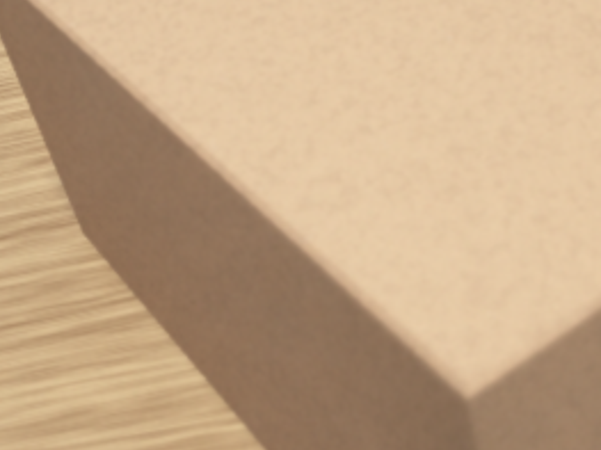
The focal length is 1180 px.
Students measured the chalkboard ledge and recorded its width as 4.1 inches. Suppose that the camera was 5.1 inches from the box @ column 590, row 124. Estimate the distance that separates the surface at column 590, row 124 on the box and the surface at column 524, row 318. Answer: Approx. 1.2 inches
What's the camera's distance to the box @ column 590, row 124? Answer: 5.1 inches
